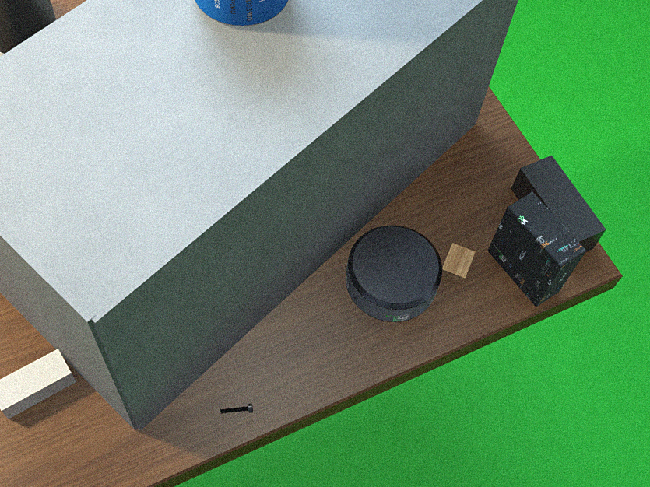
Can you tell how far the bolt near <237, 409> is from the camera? 0.742 metres
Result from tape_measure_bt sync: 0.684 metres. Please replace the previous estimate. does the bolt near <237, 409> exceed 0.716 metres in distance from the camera no
